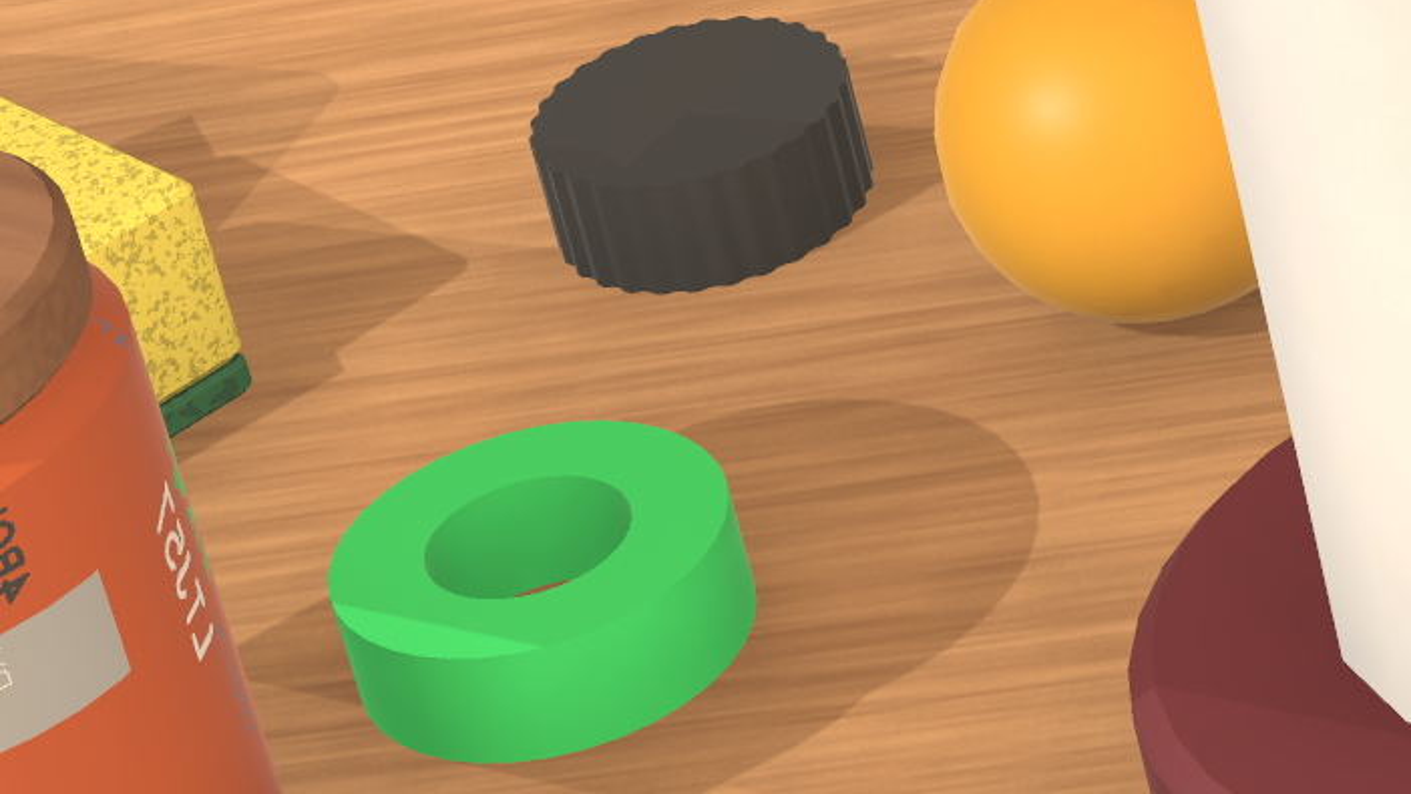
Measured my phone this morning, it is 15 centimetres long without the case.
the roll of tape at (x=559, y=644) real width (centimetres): 6
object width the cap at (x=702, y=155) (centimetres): 5
